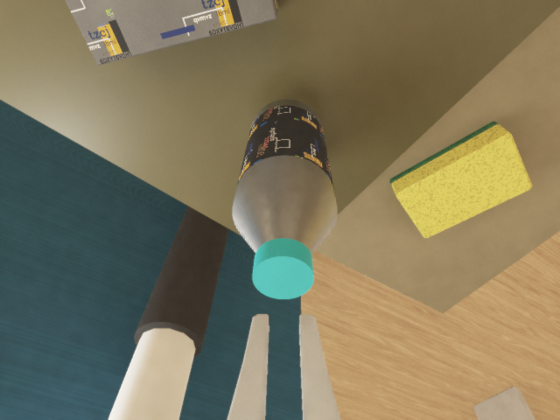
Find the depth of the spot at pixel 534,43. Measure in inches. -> The spot at pixel 534,43 sits about 10.4 inches away.
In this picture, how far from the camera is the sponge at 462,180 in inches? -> The depth is 11.9 inches.
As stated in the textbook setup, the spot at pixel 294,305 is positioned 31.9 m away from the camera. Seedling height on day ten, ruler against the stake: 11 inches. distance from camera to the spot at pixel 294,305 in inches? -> It looks closer to 31.9 inches, so I'd double-check that 31.9 m.
